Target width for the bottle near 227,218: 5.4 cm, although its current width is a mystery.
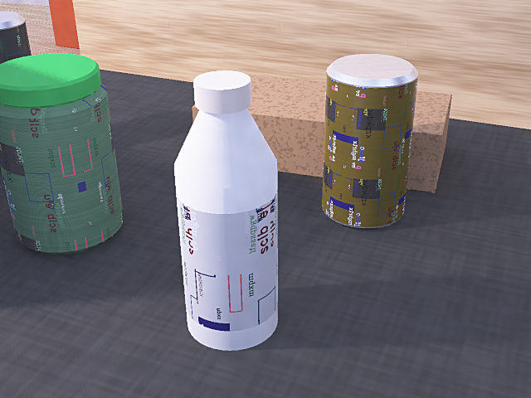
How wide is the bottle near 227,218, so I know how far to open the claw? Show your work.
Distance ≈ 38.3 cm
Edges: (178, 212), (277, 209)
Size in pixels = √((277 − 178)² + (212 − 209)²) = 99 px
Focal length ≈ 680 px
Physical size = distance × size in pixels / focal length = 38.3 × 99 / 680 = 5.6 cm
